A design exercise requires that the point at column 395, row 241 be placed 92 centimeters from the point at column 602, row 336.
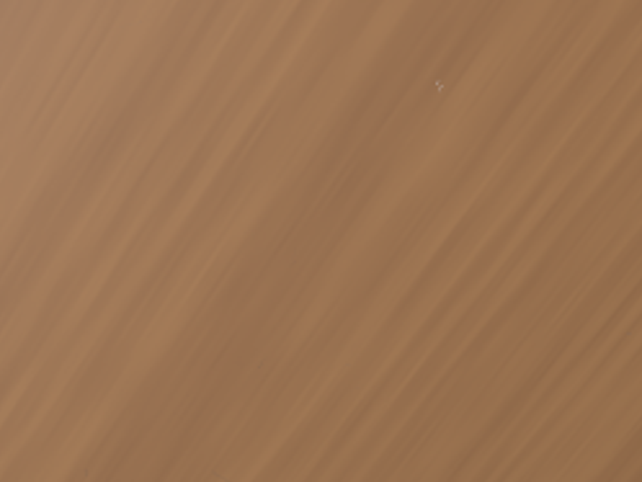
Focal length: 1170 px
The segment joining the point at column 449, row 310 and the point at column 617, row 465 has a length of 6.8 centimeters.
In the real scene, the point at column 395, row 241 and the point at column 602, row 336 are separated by 5.9 centimeters, point to point.
